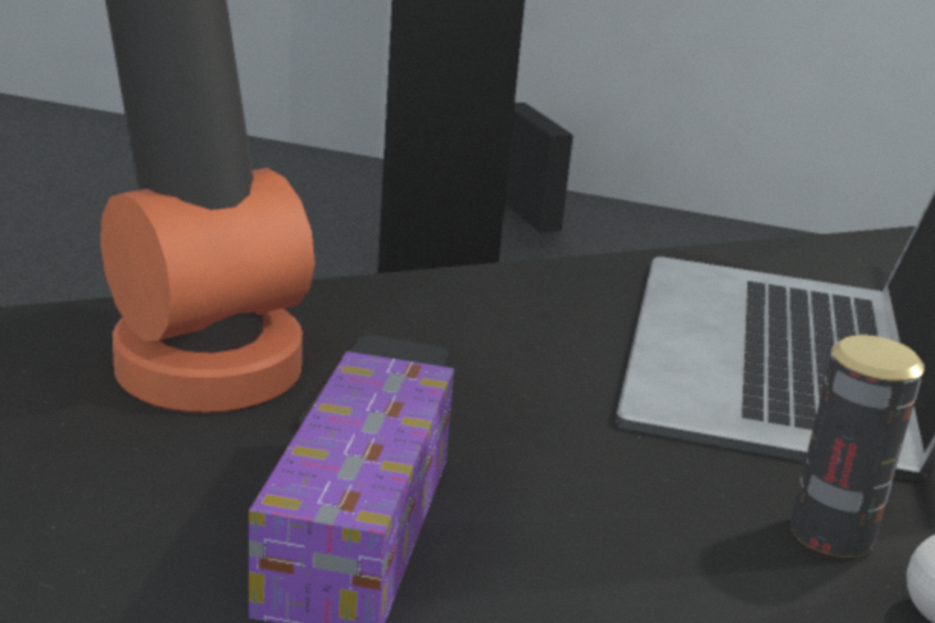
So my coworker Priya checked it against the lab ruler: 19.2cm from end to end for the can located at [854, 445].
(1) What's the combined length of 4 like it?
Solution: 76.8cm
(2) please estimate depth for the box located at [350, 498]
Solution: 89.9cm
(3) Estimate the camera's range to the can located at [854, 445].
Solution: 99.6cm
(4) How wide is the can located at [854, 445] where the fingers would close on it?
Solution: 7cm
